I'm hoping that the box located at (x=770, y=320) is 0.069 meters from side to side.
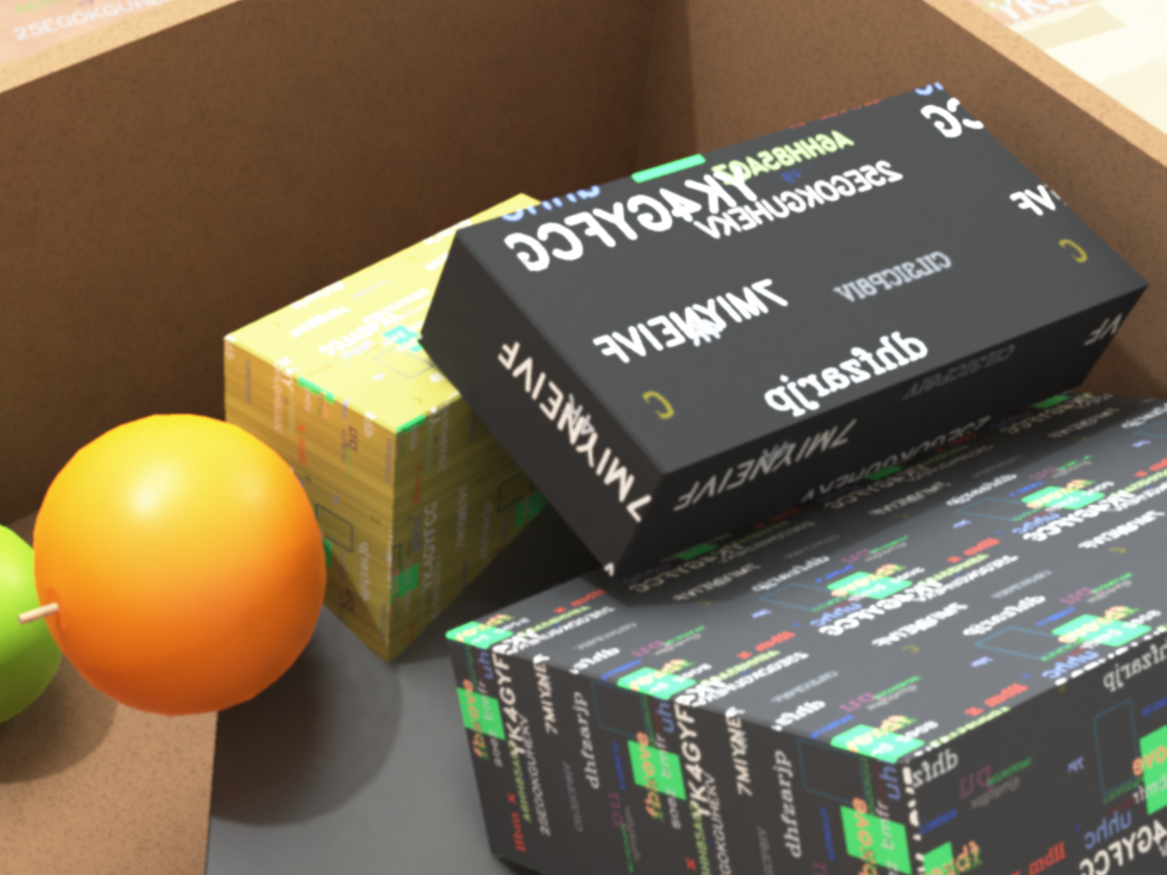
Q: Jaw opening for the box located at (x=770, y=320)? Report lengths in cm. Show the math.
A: Distance from the camera ≈ 60.4 cm
Edges: (715, 150), (852, 480)
Size in pixels = √((852 - 715)² + (480 - 150)²) = 357 px
Focal length ≈ 2310 px
Physical size = distance from the camera · size in pixels / focal length = 60.4 · 357 / 2310 = 9.3 cm
